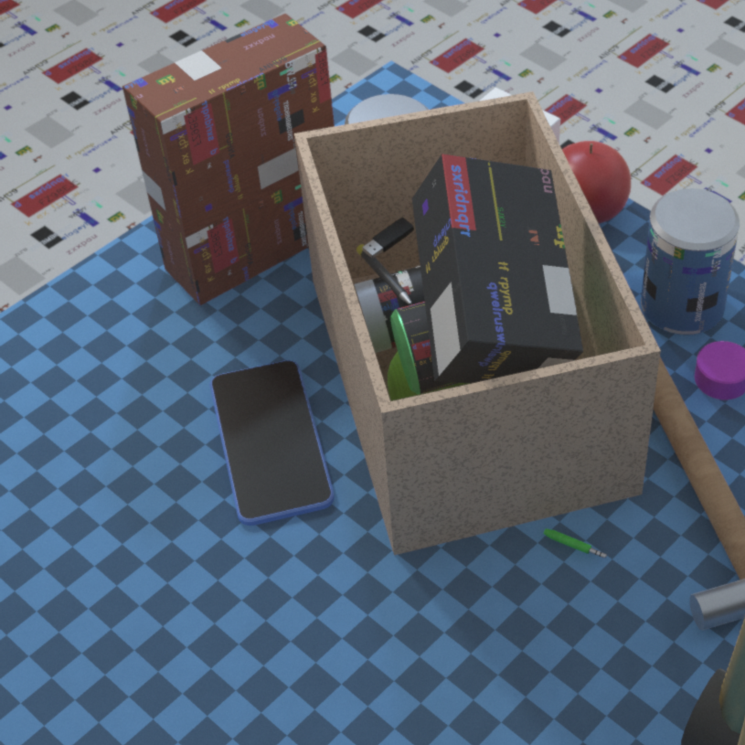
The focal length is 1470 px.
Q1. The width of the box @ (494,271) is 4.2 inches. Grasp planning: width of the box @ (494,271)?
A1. 4.2 inches

